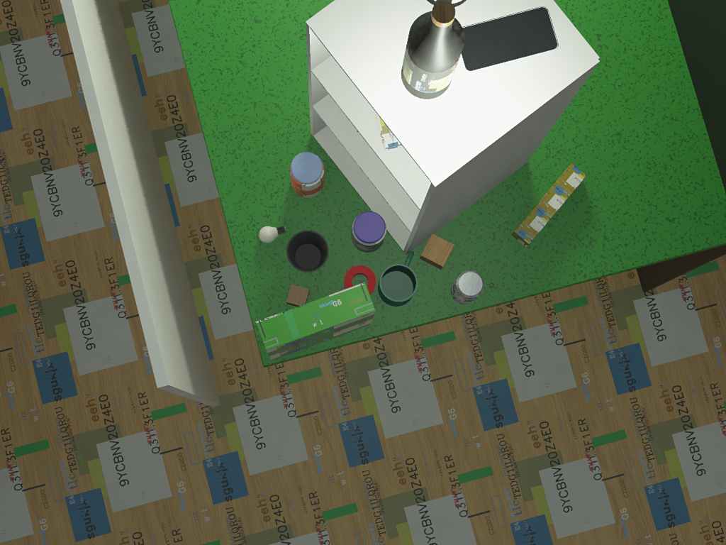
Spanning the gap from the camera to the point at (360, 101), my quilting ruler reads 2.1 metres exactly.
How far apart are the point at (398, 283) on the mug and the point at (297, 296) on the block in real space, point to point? 0.18 metres
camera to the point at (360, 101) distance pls 2.1 metres
